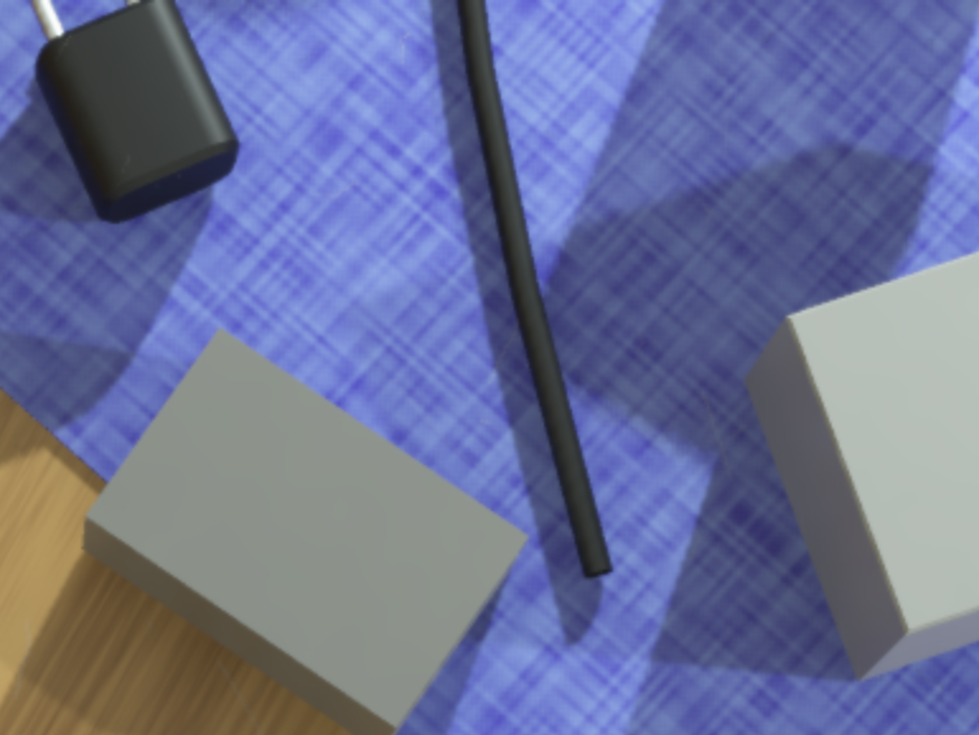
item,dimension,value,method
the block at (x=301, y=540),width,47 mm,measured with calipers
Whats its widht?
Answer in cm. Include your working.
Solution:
Physical size = 4.7 cm, as given
No estimate is needed, so the answer is 4.7 cm.
